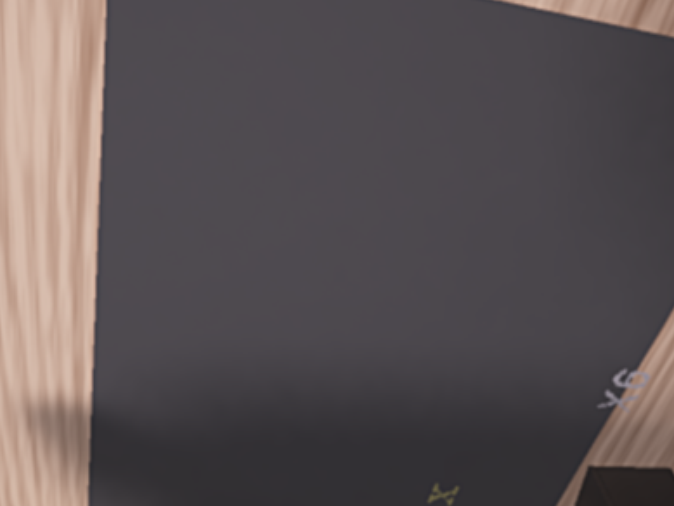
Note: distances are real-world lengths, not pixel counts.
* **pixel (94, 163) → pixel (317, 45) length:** 4.2 cm
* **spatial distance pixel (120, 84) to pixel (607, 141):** 8 cm
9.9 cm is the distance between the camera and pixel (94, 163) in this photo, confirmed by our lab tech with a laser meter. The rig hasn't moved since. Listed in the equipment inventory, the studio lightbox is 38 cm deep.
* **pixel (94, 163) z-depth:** 9.9 cm
